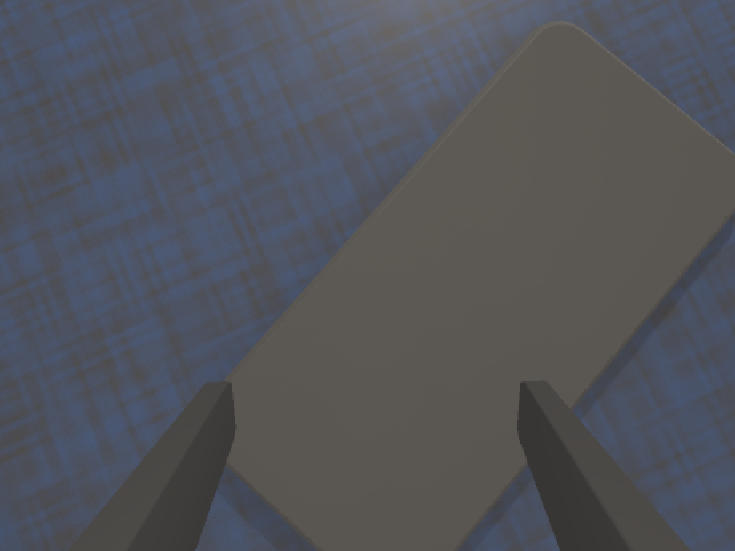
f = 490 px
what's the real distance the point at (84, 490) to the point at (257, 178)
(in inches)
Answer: The distance is about 4 inches.
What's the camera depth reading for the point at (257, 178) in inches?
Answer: Roughly 5.7 inches from the viewpoint.
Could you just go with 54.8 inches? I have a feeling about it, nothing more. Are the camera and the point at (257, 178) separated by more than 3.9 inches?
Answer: Yes.
